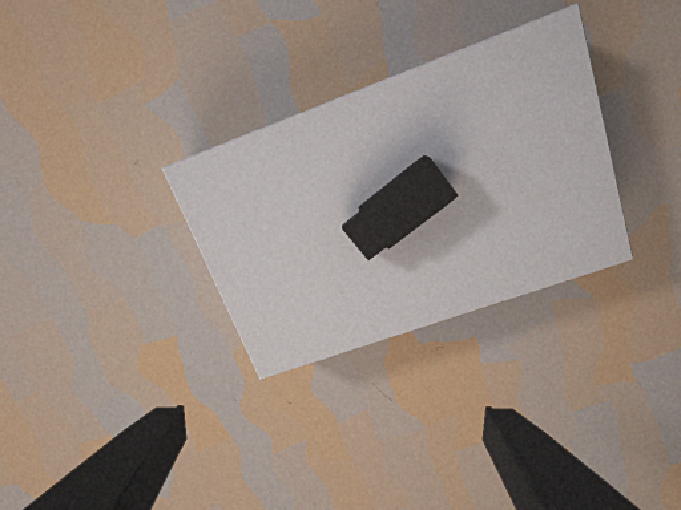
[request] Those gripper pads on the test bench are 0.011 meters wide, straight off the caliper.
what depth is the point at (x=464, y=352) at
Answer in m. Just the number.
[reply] 0.285
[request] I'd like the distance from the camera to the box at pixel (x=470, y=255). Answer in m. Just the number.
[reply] 0.225
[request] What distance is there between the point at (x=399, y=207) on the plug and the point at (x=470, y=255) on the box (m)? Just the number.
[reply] 0.051
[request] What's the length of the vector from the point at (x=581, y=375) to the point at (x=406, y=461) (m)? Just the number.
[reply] 0.13
